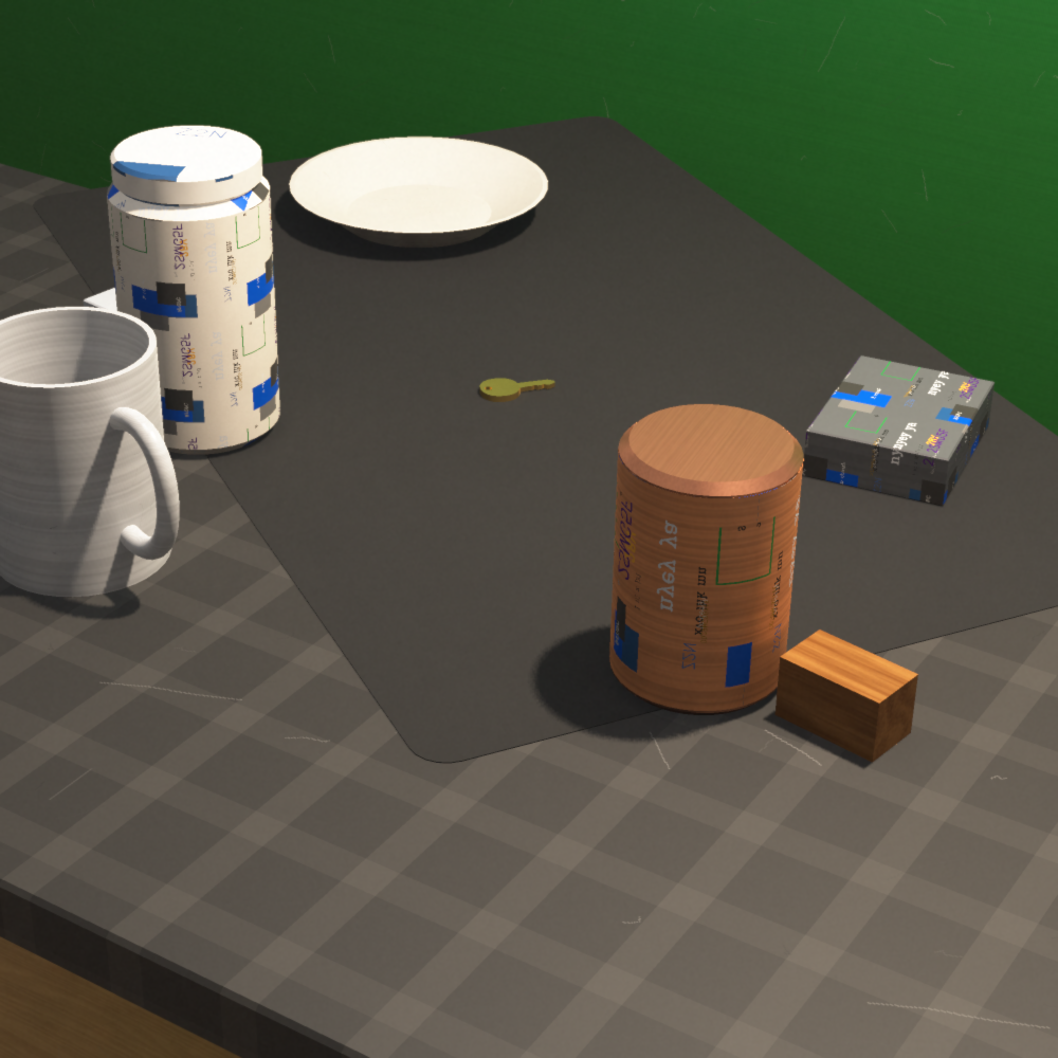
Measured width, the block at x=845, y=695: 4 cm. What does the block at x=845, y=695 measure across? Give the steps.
Actual size = 4.0 cm (your figure)
So the width is 4.0 cm.
